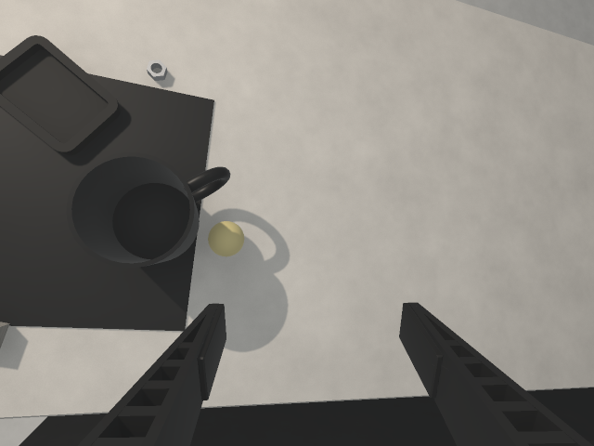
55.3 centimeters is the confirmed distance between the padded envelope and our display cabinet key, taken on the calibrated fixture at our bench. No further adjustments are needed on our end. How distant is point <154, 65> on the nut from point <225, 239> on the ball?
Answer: ~18.6 centimeters
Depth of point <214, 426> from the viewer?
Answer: ~69.5 centimeters
